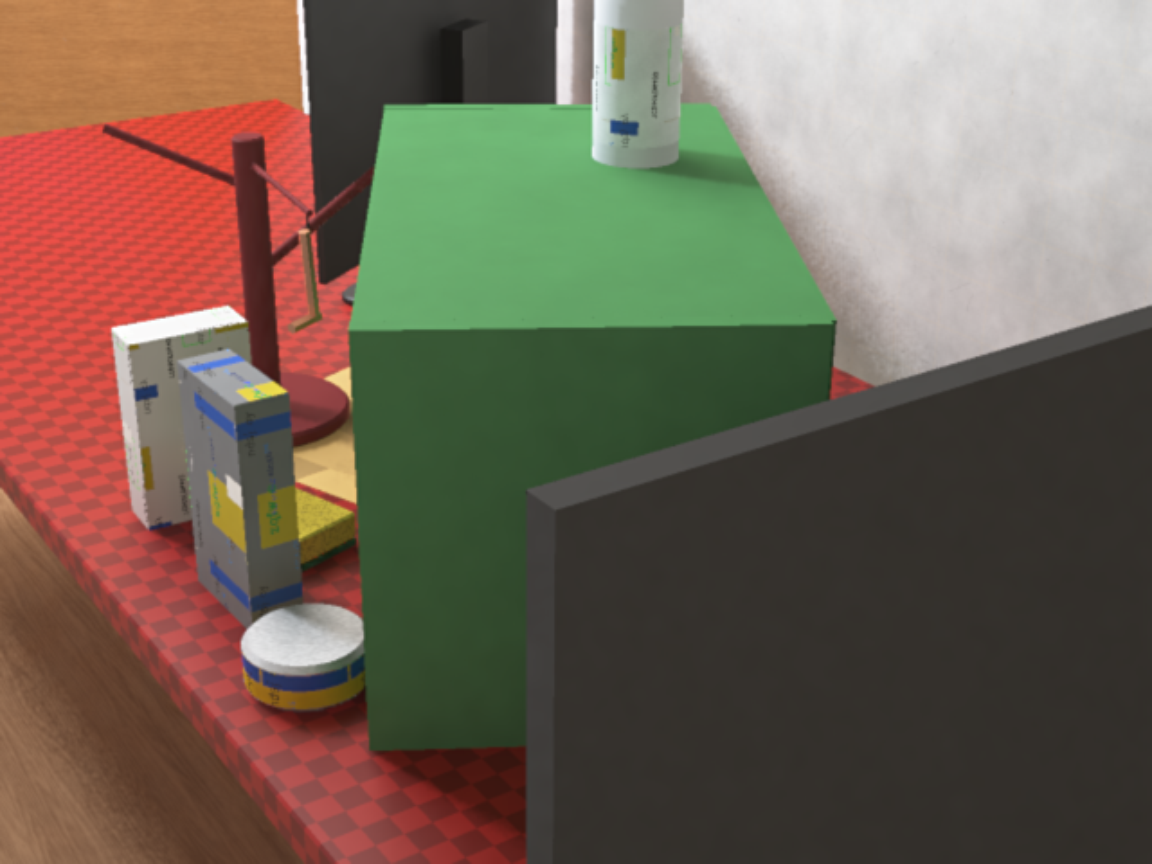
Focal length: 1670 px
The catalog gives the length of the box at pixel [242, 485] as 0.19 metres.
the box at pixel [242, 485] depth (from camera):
1.12 metres
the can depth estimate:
1.08 metres
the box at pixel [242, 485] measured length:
0.19 metres
